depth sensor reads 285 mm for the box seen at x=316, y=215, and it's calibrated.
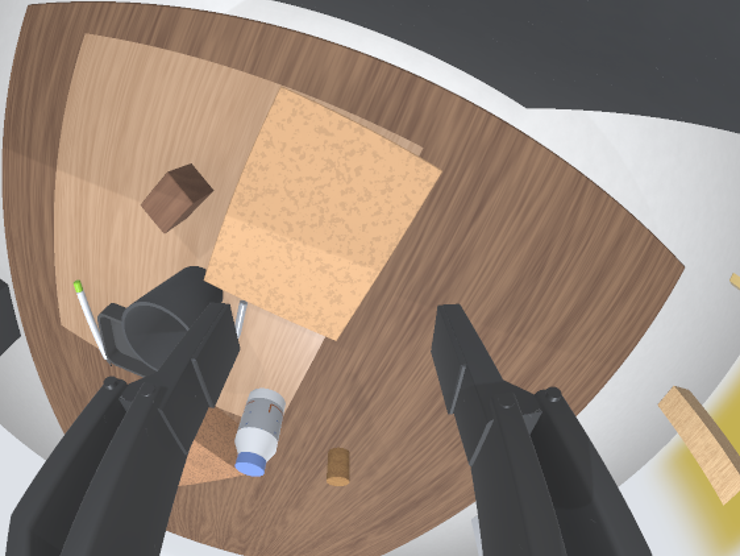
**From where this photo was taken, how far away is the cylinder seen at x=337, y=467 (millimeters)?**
About 509 mm.

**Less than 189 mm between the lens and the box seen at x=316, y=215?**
No.

